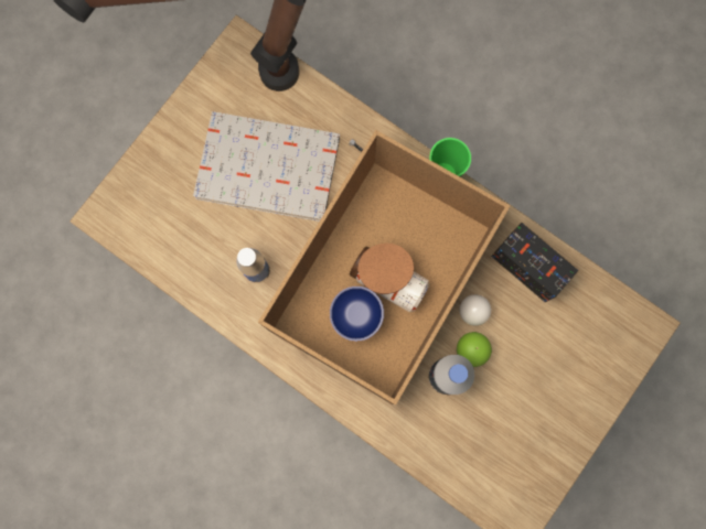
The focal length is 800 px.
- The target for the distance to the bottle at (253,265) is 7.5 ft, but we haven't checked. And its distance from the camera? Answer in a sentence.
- The camera is separated from the bottle at (253,265) by 4.4 ft.
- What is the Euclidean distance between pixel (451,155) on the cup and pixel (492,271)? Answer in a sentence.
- The direct distance between pixel (451,155) on the cup and pixel (492,271) works out to 0.7 ft.
